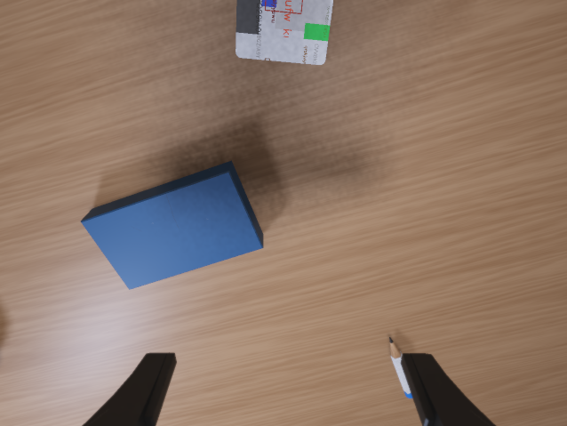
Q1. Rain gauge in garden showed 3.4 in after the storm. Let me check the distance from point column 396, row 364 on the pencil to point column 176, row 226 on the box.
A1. Roughly 9.6 in.

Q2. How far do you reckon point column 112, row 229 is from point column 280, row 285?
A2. Roughly 5.3 in.

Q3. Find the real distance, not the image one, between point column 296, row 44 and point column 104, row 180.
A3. Roughly 6.1 in.

